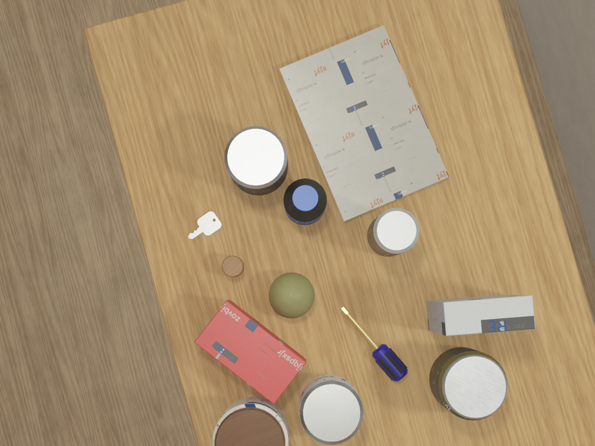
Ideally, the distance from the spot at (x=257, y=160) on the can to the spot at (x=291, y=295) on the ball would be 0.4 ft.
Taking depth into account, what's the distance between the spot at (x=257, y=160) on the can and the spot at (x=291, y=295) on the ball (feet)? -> Roughly 0.6 ft.
